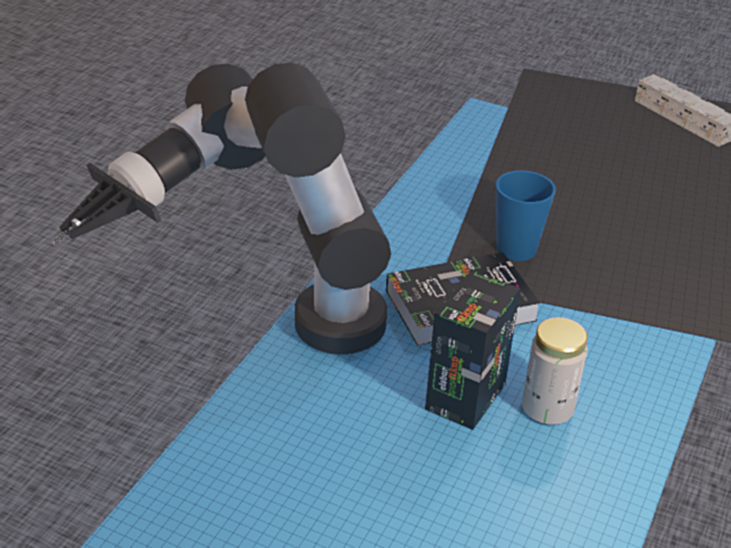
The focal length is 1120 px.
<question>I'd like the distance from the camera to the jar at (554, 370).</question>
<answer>1.27 meters.</answer>
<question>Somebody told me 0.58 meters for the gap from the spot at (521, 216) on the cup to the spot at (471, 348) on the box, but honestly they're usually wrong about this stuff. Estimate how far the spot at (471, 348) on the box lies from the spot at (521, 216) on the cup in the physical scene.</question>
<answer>0.33 meters.</answer>
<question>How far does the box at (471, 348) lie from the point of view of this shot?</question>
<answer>1.25 meters.</answer>
